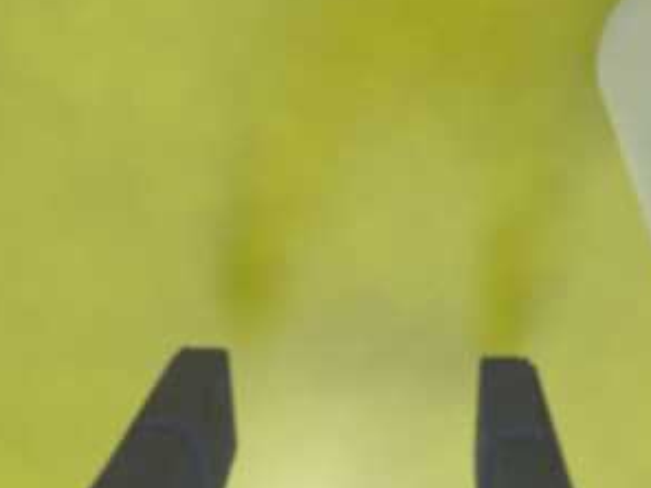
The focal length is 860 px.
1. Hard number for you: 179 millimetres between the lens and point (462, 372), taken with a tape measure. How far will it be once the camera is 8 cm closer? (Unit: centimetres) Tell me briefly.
That comes to 9.9 cm.
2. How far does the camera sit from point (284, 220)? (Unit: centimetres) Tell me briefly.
Measured from the camera, point (284, 220) is 16.7 cm away.
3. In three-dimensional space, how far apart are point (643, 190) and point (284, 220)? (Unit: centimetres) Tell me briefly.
As the crow flies, point (643, 190) to point (284, 220) is 8 cm.
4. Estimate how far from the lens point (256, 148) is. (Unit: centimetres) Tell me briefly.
Relative to the camera, point (256, 148) sits at a depth of 16 cm.
